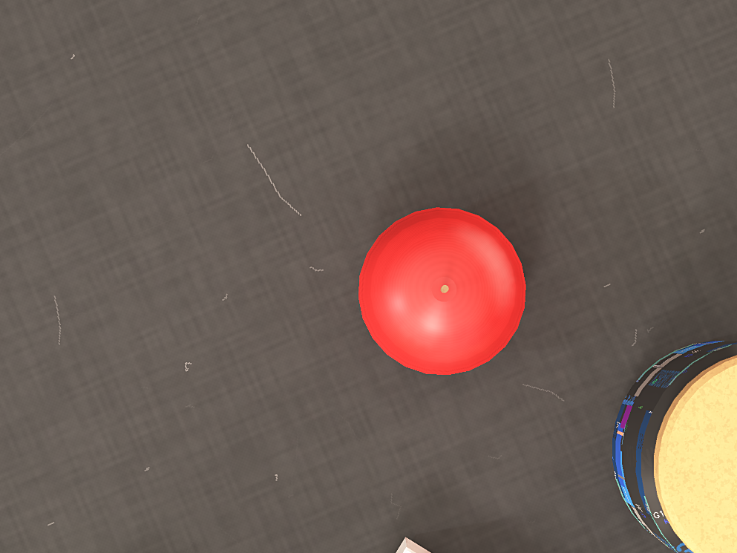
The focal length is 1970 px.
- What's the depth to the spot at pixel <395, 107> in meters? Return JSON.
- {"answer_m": 0.741}
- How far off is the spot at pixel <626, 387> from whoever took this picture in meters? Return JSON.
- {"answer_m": 0.736}
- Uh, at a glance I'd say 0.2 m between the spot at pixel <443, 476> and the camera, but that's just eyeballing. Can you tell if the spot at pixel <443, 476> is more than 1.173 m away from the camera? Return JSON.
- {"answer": false}
